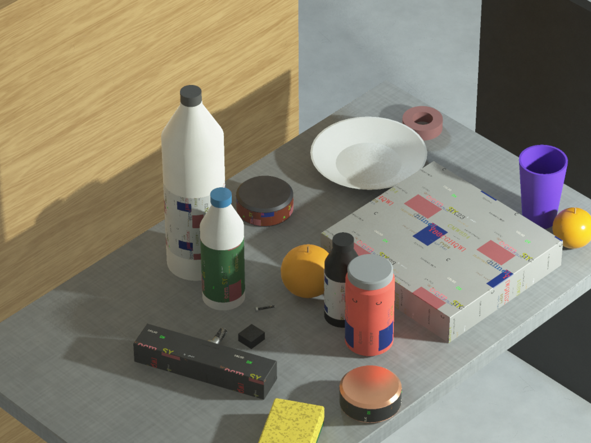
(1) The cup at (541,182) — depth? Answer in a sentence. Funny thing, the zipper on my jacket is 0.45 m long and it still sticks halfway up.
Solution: I'd estimate 3.9 m.
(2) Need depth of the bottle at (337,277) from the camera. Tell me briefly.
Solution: 3.75 m or so.
